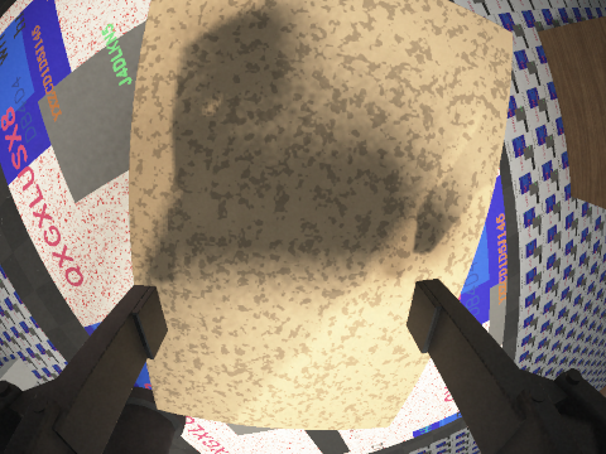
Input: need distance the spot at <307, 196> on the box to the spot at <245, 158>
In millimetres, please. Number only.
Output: 28
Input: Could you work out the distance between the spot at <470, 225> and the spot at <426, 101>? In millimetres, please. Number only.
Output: 61
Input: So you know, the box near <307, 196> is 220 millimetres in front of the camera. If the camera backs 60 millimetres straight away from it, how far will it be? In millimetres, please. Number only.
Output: 280
